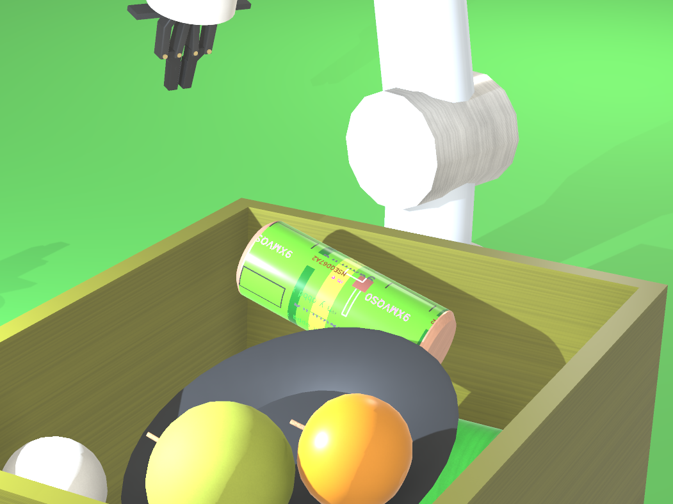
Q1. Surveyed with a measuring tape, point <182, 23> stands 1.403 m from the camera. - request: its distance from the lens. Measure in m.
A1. 1.403

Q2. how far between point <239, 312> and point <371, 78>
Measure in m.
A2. 0.948

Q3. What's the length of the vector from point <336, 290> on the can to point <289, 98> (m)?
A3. 0.955

